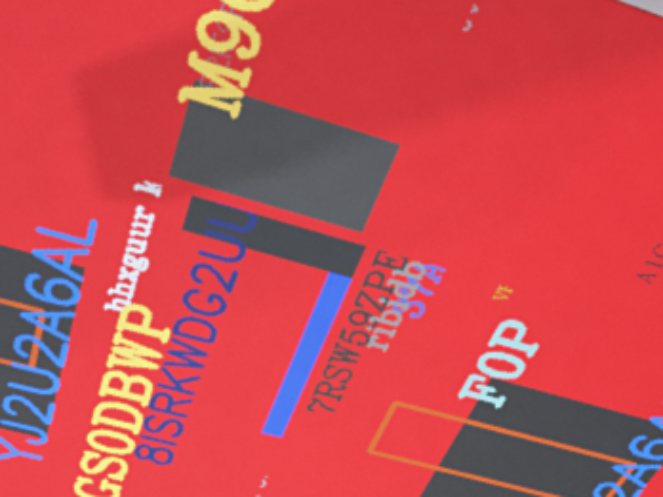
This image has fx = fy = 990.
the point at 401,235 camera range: 13.2 cm
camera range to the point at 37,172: 12.9 cm
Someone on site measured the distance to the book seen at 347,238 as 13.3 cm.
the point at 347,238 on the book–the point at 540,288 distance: 2.8 cm
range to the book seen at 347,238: 13.3 cm
